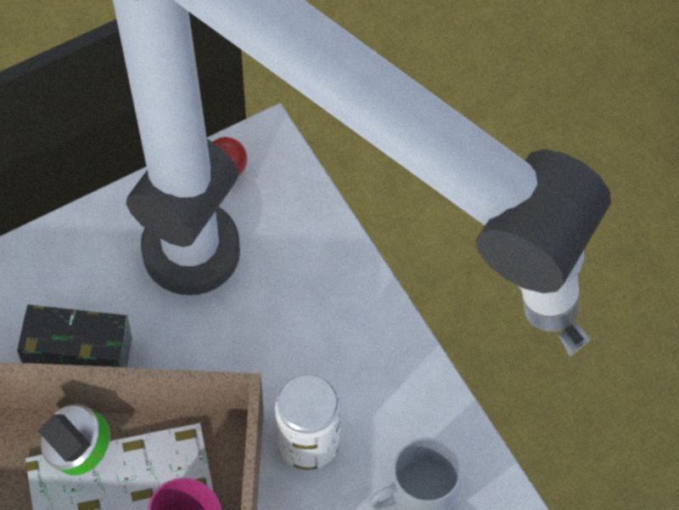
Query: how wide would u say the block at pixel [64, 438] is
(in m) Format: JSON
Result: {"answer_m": 0.04}
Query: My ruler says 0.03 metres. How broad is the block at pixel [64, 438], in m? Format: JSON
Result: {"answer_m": 0.03}
